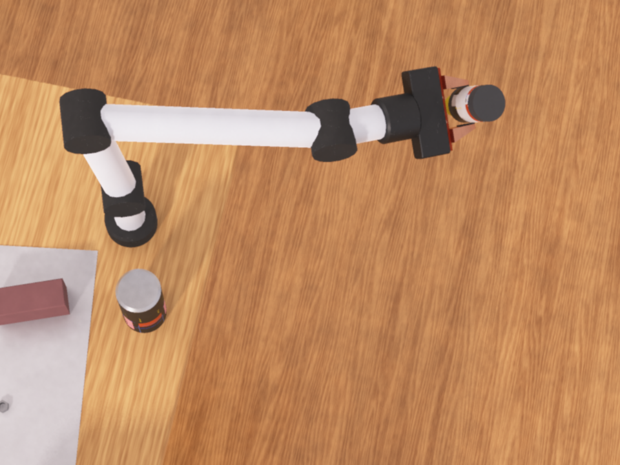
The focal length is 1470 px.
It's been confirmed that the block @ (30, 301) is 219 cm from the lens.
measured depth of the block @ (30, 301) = 219 cm.
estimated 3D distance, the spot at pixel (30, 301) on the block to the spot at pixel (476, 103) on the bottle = 73 cm.
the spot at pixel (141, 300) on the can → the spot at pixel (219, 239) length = 111 cm.
